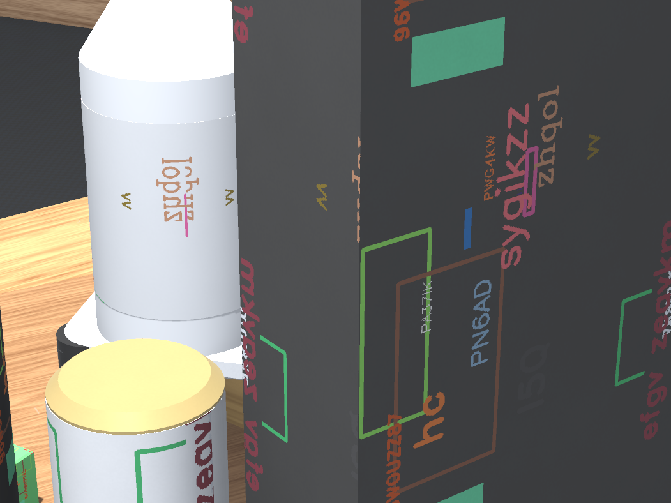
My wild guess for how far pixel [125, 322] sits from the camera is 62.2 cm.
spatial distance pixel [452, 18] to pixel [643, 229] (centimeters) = 10.8
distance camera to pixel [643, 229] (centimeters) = 46.2
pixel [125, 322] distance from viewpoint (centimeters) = 55.8
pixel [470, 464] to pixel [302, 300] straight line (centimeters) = 7.2
